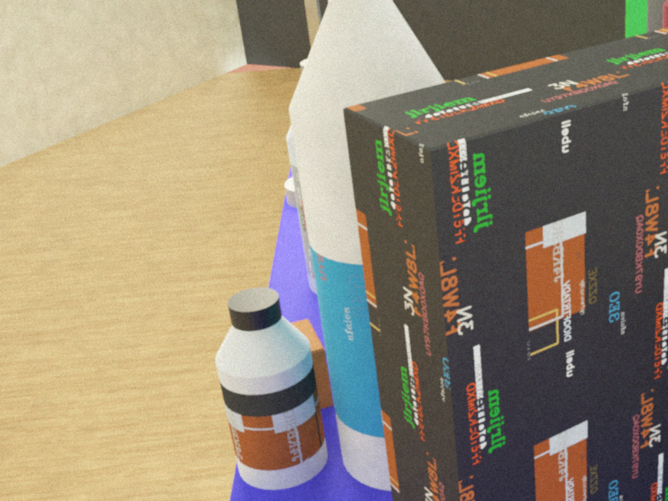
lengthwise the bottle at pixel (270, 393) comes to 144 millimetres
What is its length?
Using the given value, 144 millimetres.

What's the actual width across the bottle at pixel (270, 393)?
62 millimetres wide.

